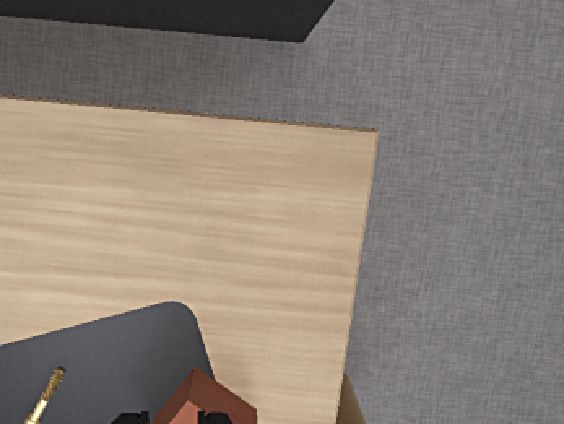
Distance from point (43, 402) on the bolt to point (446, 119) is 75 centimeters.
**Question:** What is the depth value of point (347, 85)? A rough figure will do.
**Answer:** 90 centimeters

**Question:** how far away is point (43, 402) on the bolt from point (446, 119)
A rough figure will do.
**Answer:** 75 centimeters

